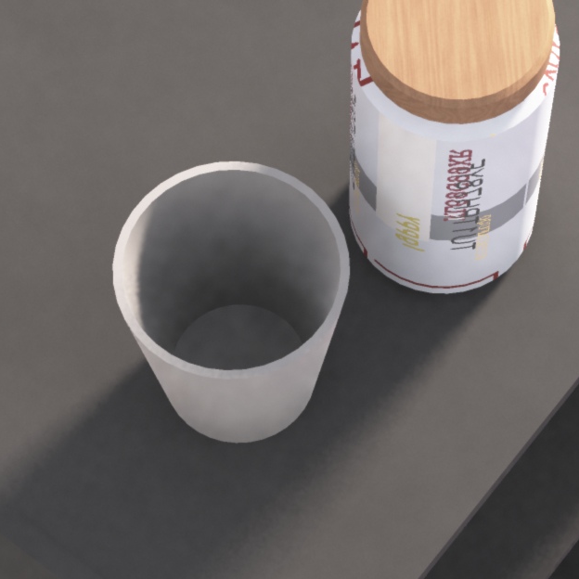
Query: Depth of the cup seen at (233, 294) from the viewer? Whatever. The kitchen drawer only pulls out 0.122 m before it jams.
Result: 1.015 m
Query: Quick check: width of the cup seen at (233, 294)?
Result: 0.075 m
